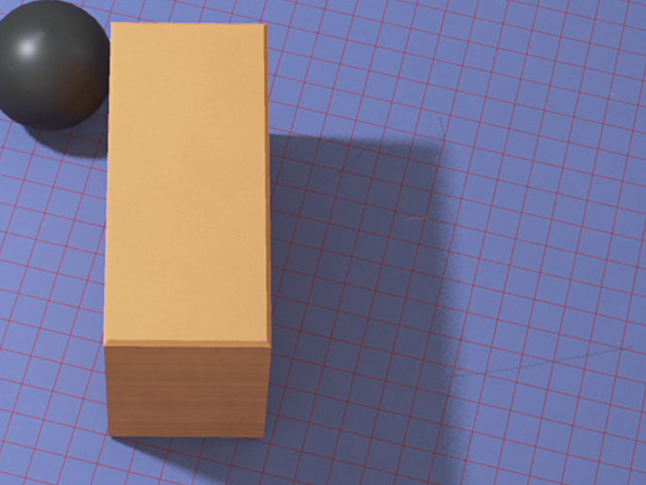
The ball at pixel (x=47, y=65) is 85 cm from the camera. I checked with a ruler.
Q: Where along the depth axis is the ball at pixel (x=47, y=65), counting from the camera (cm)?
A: 85 cm
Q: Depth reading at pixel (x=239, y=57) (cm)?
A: Approximately 81.9 cm
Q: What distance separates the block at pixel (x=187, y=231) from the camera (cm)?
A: Approximately 78.8 cm
